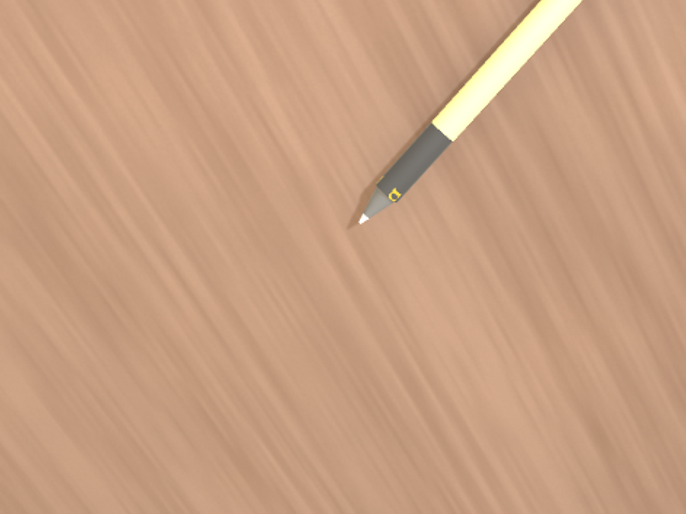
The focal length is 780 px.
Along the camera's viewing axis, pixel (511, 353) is 0.237 metres out.
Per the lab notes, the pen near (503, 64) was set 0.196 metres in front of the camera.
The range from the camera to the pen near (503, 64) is 0.196 metres.
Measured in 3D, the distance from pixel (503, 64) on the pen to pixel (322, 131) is 0.049 metres.
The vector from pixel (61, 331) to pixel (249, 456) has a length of 0.067 metres.
